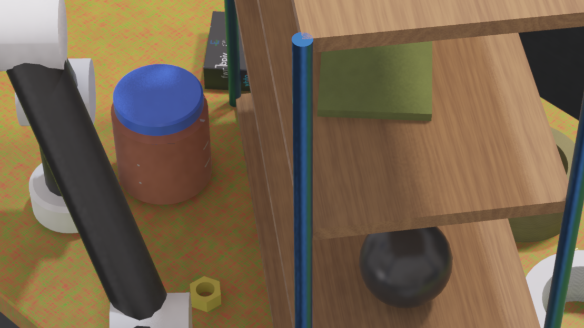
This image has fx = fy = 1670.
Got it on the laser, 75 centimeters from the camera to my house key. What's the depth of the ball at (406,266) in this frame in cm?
118.2 centimeters

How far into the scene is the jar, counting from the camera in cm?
145.5 centimeters

